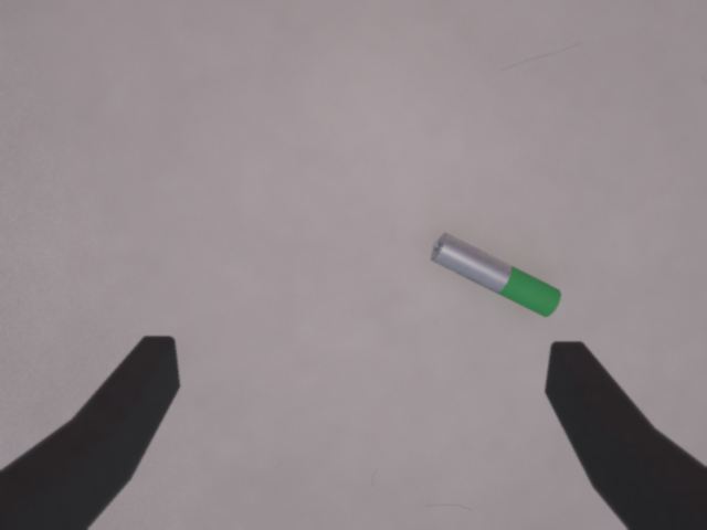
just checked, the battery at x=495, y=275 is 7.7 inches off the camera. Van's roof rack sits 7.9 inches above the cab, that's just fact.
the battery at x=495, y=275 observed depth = 7.7 inches
